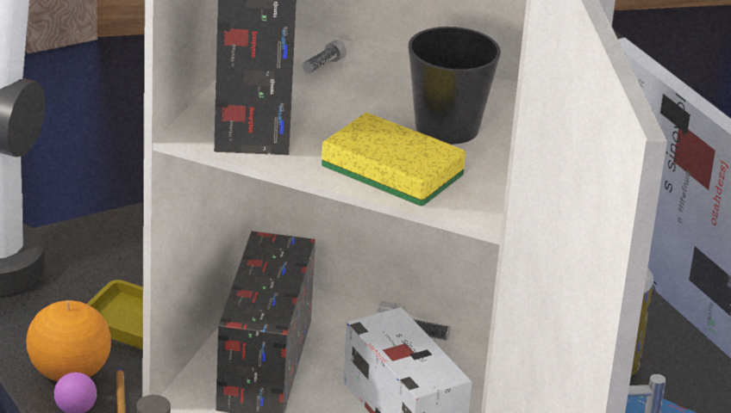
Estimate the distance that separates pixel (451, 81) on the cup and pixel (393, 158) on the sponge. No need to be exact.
0.1 meters
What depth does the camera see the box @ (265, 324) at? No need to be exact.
2 meters
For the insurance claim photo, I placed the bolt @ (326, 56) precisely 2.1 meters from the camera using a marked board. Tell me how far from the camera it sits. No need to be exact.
2.1 meters
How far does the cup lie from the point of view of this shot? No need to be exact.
2 meters
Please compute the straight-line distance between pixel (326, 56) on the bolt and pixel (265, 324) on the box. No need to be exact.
0.3 meters
